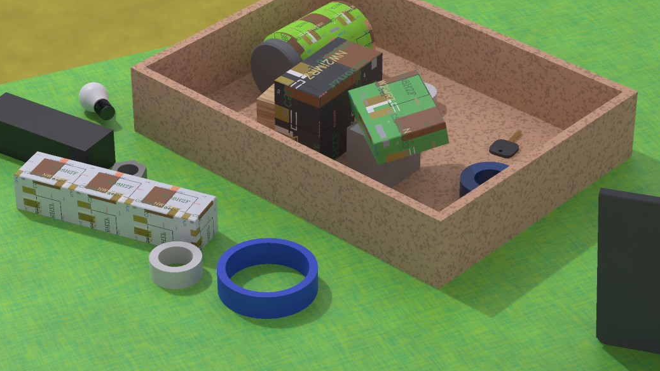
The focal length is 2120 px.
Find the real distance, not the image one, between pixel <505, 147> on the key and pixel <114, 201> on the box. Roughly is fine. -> Somewhere around 0.4 m.
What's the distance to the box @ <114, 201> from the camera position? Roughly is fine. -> Roughly 2 m from the viewpoint.
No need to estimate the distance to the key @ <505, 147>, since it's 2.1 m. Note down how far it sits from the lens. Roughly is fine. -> You said it's 2.1 m.
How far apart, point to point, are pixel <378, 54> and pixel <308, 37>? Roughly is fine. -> It comes to 0.1 m.
